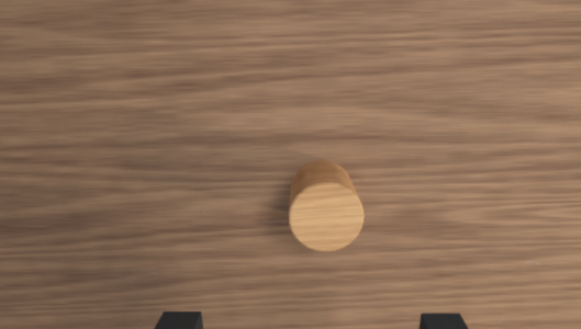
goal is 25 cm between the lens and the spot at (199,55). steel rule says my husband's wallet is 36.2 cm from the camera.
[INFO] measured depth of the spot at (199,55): 22.6 cm
